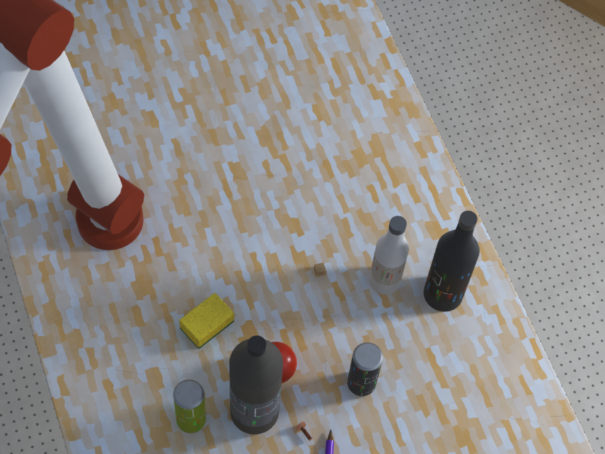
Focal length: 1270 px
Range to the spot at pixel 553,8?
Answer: The spot at pixel 553,8 sits about 12.7 feet away.
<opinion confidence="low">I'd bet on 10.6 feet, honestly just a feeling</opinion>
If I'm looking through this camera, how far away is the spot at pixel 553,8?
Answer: Around 12.7 feet.
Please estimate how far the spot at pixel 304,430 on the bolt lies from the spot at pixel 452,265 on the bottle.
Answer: The distance is about 1.3 feet.
